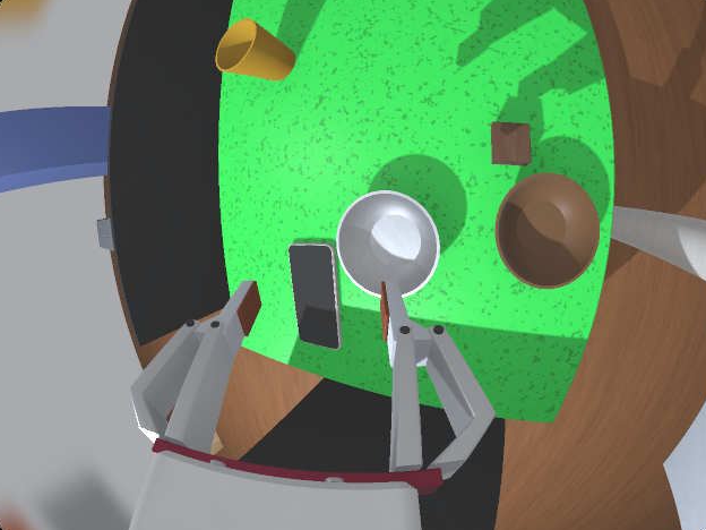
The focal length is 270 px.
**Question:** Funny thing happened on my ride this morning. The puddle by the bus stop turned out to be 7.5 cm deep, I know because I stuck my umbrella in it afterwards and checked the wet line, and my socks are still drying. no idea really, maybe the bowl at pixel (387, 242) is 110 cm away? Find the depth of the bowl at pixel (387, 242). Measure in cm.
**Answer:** 30.3 cm

